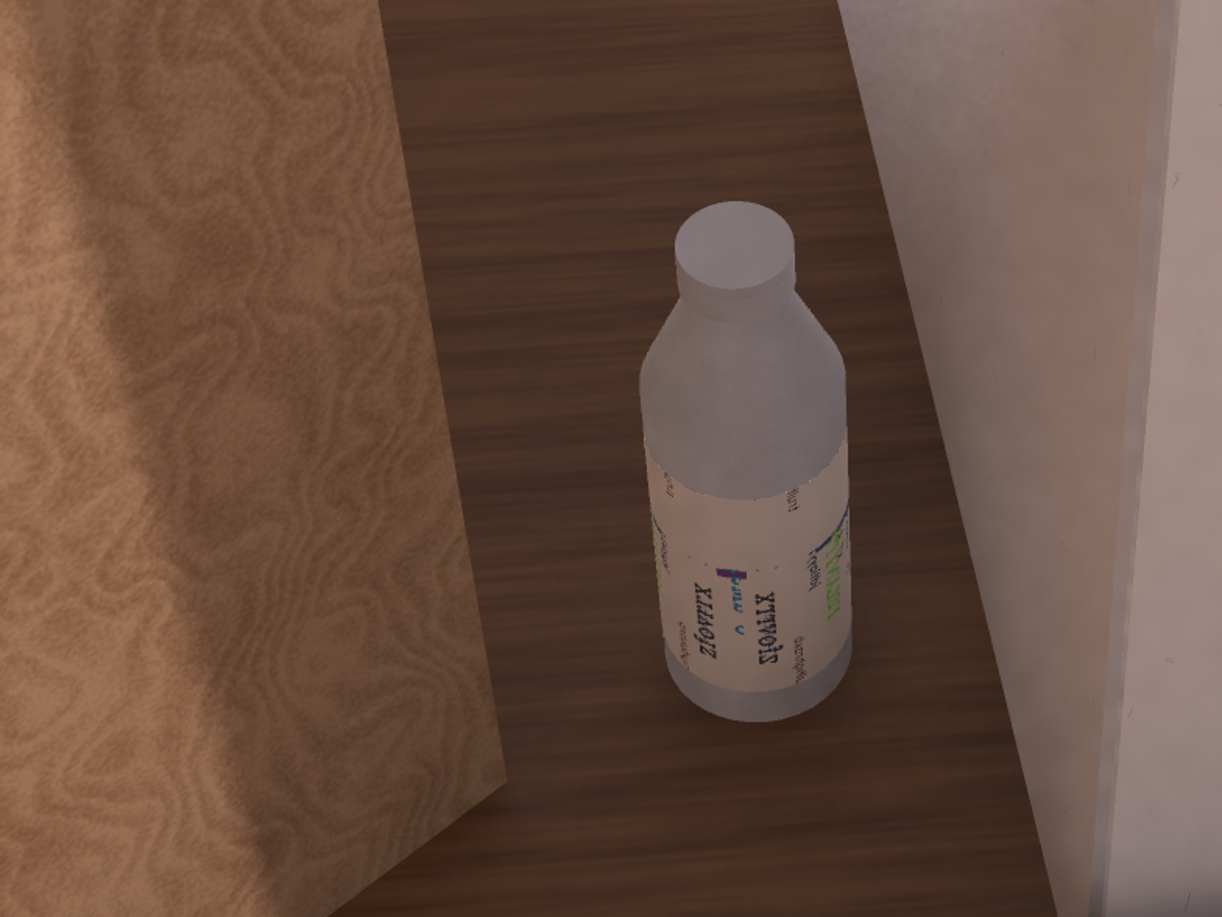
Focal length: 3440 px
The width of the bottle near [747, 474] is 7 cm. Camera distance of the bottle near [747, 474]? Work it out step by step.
True size = 7.0 cm (given)
Edge pixels: (646, 464), (847, 458)
Apparent size = √((847 - 646)² + (464 - 458)²) = 201 px
Distance = focal length · true size / apparent size = 3440 · 7.0 / 201 = 119.8 cm
